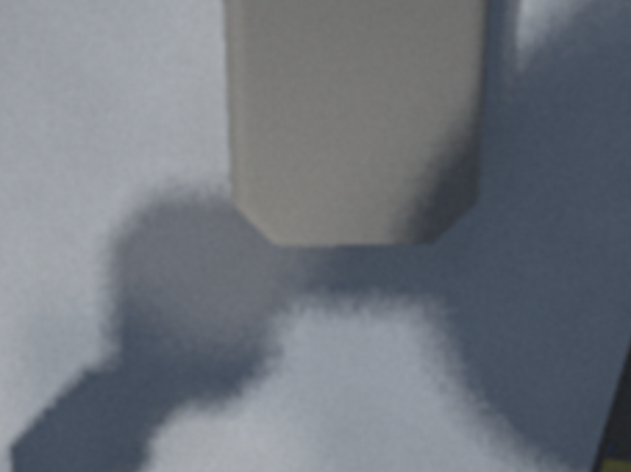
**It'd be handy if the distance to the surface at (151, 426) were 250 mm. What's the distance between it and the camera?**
150 mm

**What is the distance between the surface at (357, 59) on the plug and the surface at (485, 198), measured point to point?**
30 mm

